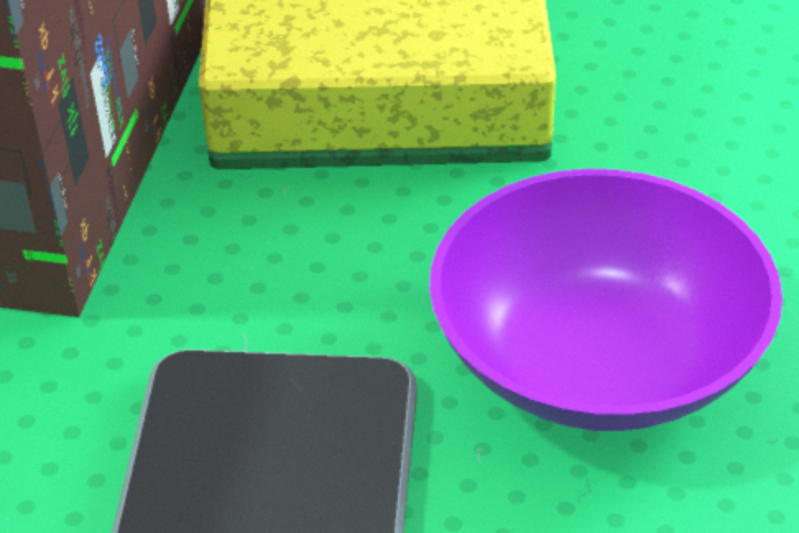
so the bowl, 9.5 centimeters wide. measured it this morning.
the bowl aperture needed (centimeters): 9.5
